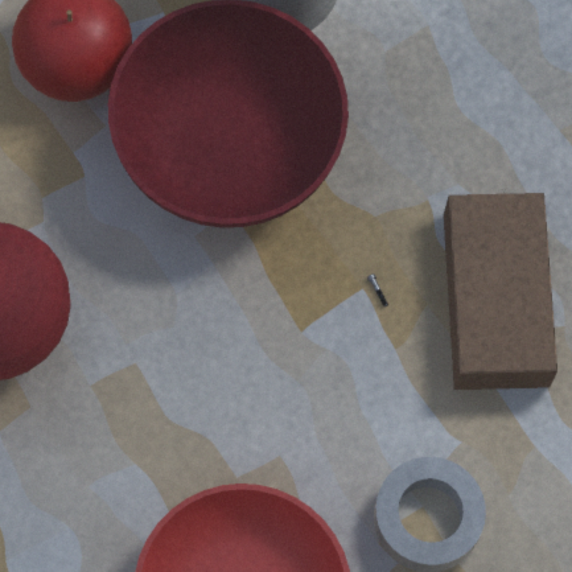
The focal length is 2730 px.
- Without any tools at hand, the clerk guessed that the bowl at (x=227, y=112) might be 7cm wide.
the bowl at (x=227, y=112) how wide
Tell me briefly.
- Close to 12cm.
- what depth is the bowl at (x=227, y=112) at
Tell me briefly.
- Maybe 143cm.
